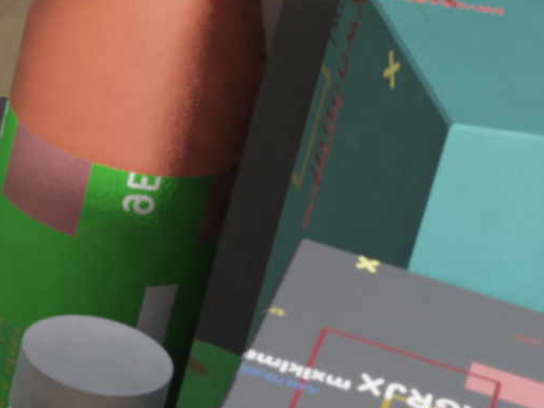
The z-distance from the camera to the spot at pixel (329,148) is 501mm.
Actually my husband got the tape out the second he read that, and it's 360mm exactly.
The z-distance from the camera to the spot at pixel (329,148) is 360mm.
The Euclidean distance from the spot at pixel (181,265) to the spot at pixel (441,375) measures 173mm.
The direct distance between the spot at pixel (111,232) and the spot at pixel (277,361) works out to 169mm.
